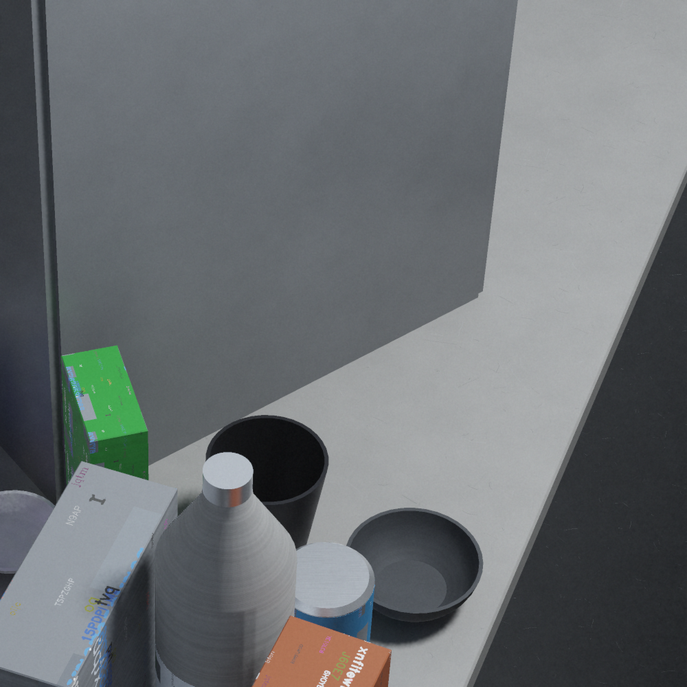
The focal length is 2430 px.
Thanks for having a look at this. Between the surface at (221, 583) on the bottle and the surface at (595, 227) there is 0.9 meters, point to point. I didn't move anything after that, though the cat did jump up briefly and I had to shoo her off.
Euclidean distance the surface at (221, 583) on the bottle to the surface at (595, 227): 0.9 meters
